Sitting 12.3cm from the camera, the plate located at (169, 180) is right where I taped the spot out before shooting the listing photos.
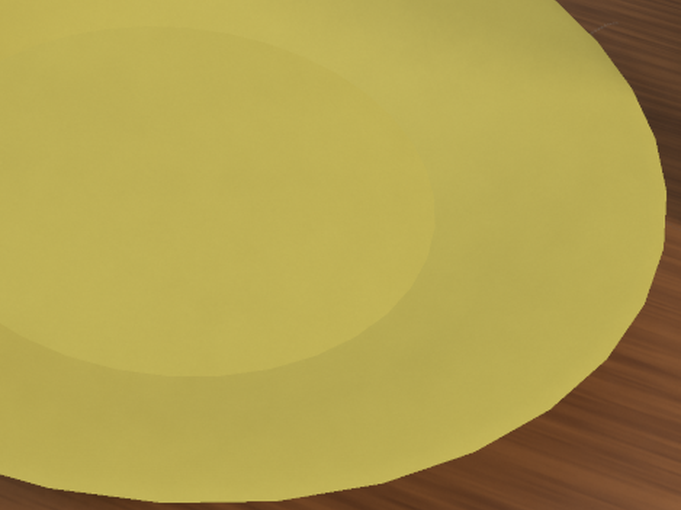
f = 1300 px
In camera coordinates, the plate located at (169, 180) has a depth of 12.3cm.
